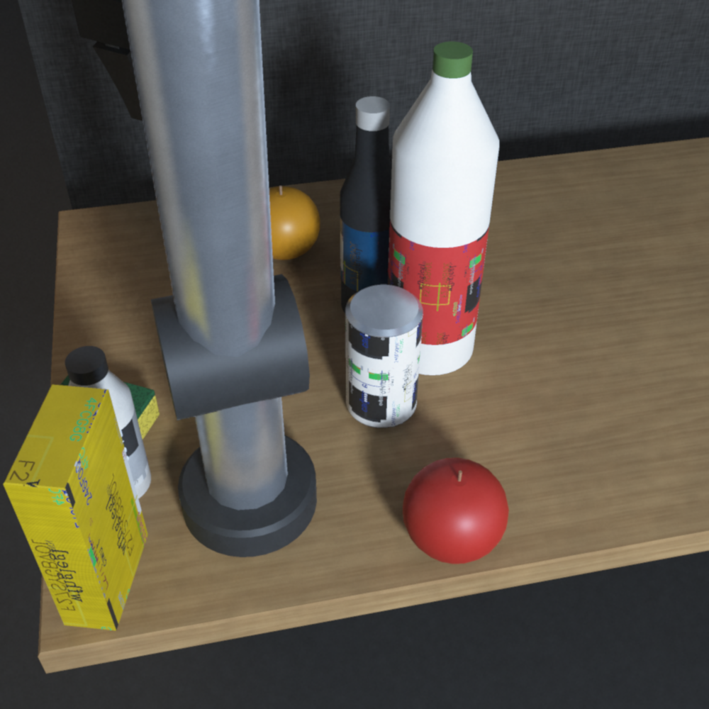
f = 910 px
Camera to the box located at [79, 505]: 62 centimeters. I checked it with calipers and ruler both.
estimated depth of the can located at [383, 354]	80.1 centimeters
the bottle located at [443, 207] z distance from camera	78.3 centimeters
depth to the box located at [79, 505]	62 centimeters
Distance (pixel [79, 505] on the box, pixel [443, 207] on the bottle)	38.6 centimeters
